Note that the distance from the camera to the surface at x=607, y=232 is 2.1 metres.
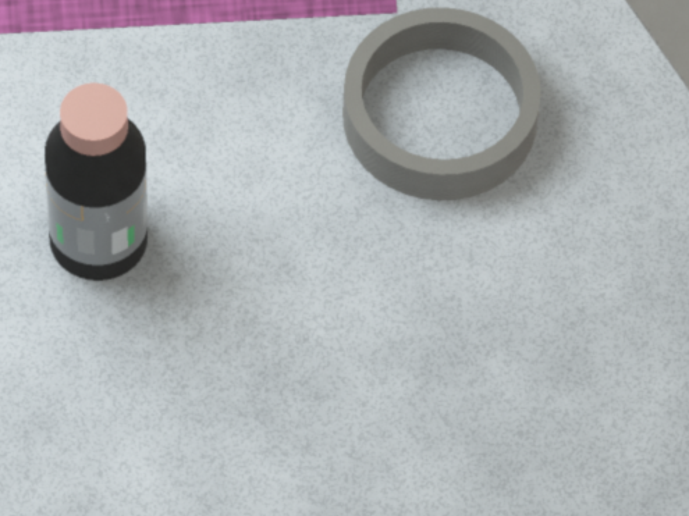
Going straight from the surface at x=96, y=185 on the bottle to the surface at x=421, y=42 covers 0.2 metres.
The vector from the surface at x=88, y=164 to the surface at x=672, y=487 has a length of 0.3 metres.
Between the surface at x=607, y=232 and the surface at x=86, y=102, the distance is 0.3 metres.
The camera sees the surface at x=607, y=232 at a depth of 2.1 metres.
